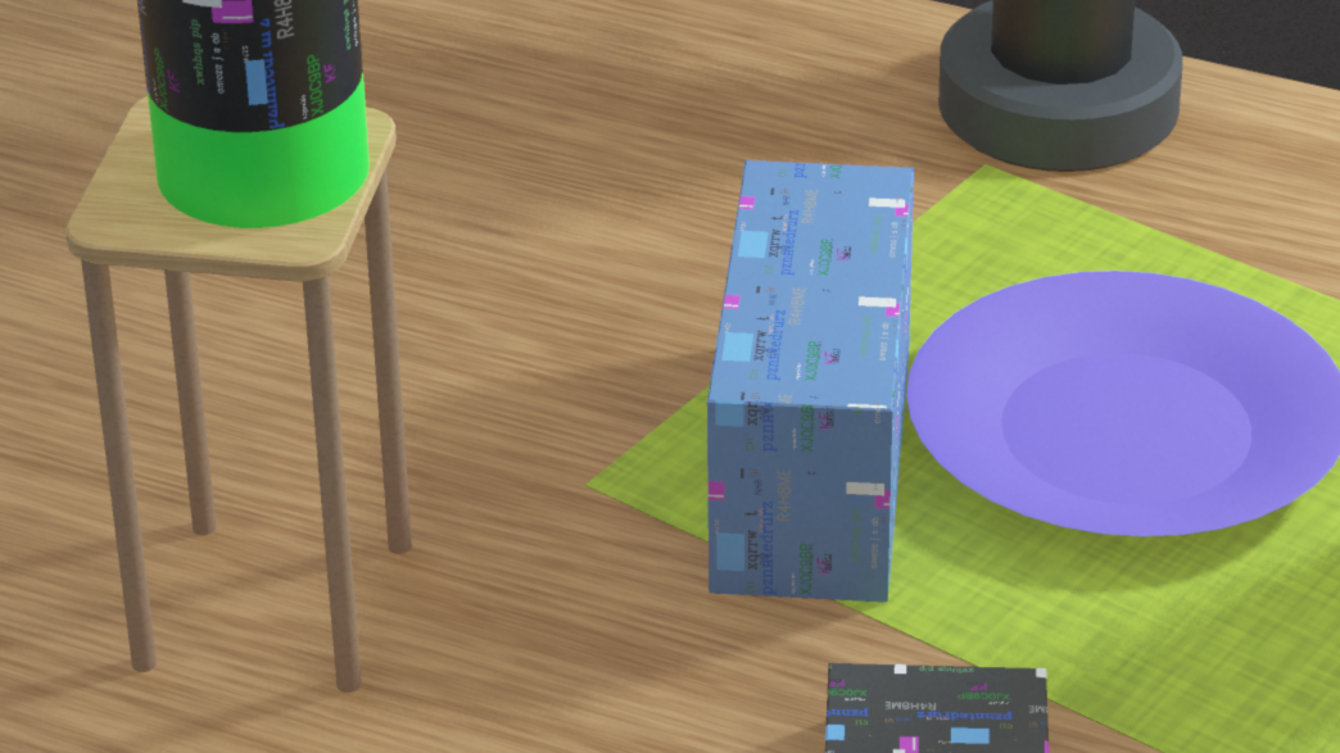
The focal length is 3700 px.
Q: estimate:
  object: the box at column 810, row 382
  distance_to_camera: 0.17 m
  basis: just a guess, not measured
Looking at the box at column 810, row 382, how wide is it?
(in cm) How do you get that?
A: Depth ~ 141.0 cm
Edge pixels: (711, 375), (905, 385)
Span in pixels = sqrt((905 - 711)**2 + (385 - 375)**2) = 194 px
Real span = depth * span in pixels / focal length = 141.0 * 194 / 3700 = 7.4 cm
